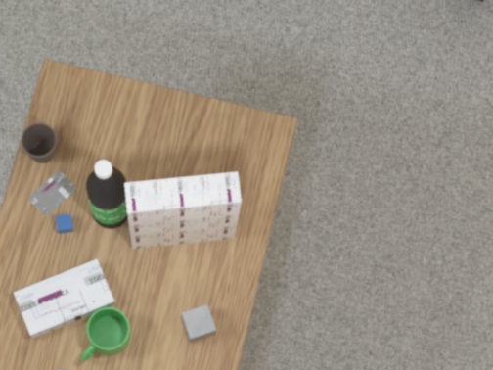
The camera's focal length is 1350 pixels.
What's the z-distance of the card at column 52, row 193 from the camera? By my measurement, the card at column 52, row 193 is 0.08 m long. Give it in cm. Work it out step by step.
Actual span ~ 8.0 cm (your figure)
Opposite edges: (37, 207), (67, 179)
Apparent span = sqrt((67 - 37)**2 + (207 - 179)**2) = 41 px
Depth = focal length * actual span / apparent span = 1350 * 8.0 / 41 = 263.4 cm
